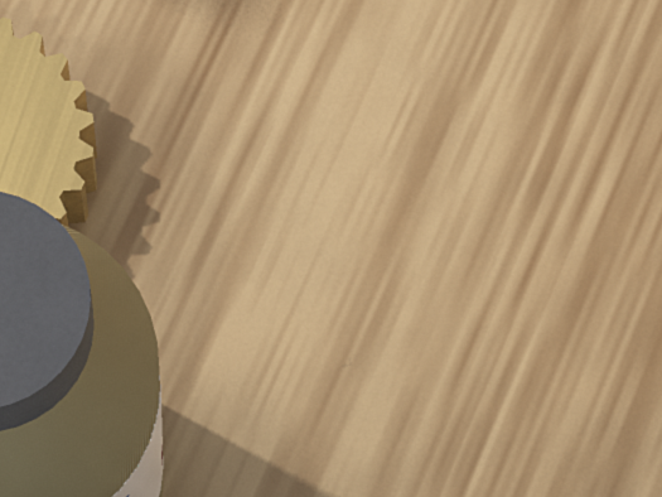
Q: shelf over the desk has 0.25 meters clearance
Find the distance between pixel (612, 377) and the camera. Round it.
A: 0.43 meters
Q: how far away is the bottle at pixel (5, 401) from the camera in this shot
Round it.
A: 0.3 meters
